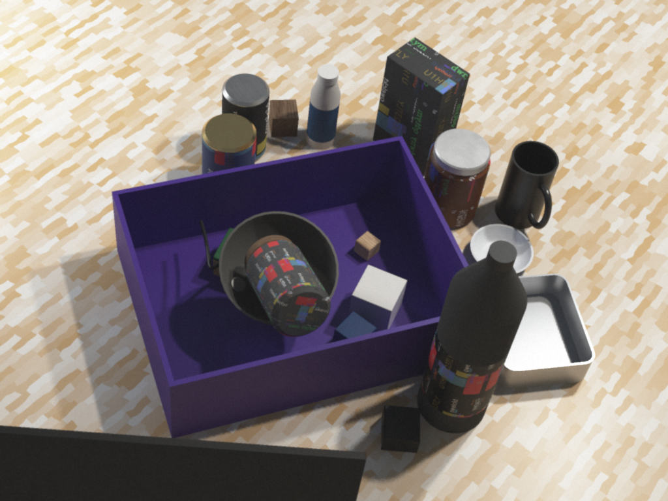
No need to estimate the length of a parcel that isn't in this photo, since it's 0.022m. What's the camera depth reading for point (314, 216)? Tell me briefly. I'd say 1.59m.
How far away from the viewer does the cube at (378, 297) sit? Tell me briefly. Roughly 1.44m from the viewpoint.
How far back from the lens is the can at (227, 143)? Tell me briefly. Close to 1.52m.
